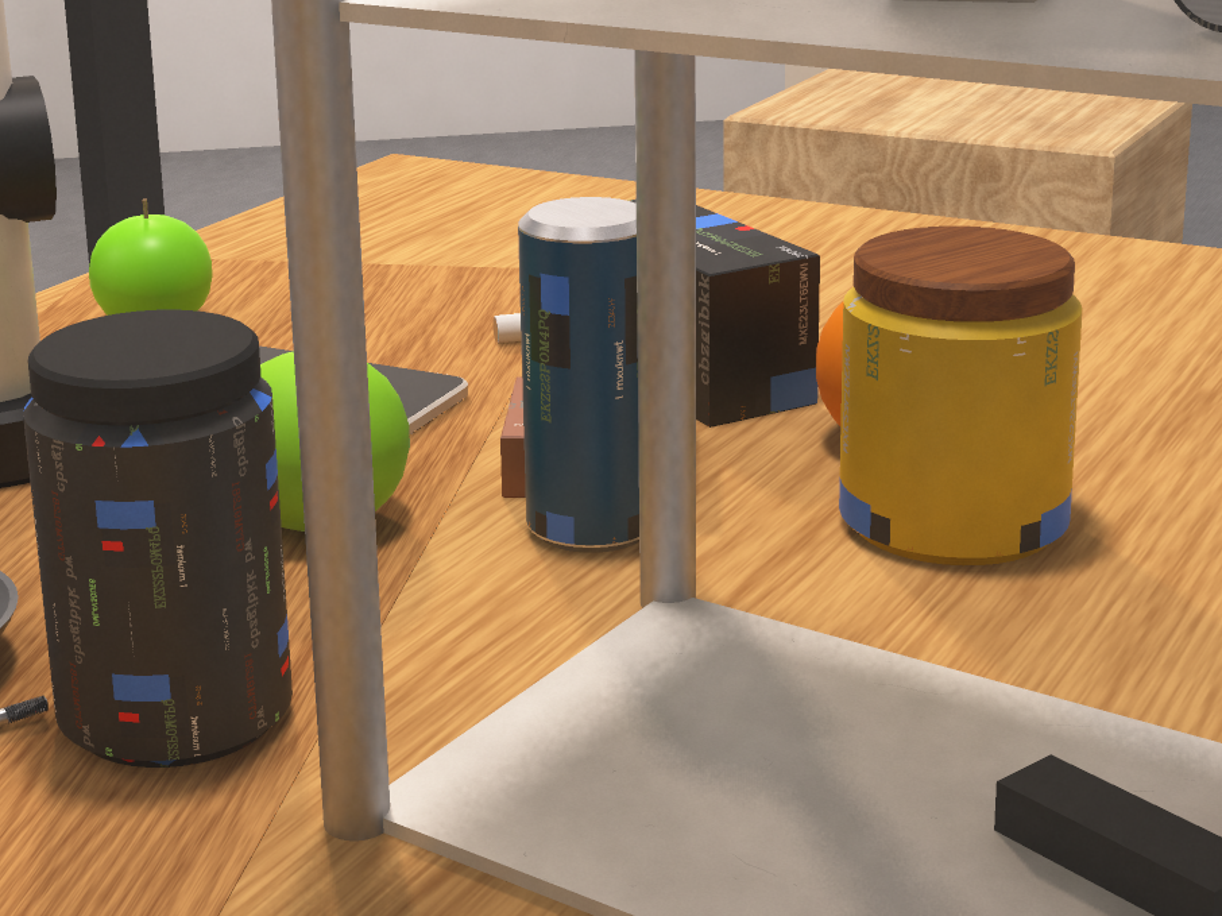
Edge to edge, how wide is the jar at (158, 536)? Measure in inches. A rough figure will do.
3 inches.
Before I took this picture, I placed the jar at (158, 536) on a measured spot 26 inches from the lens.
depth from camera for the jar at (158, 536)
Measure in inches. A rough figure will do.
26 inches.
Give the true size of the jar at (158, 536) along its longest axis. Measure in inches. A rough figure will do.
6 inches.
